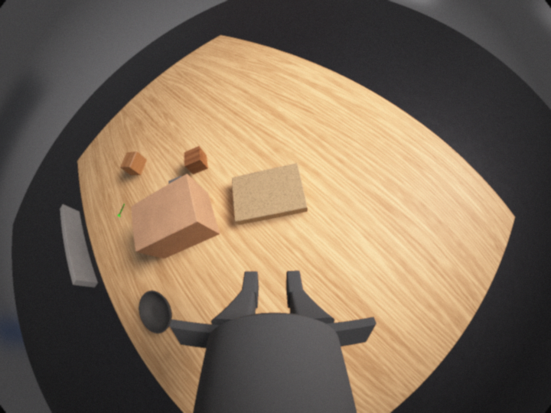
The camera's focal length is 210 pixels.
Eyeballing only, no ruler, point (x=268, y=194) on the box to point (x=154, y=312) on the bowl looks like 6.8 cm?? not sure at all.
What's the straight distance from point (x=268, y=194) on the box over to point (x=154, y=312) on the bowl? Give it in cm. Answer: 32.3
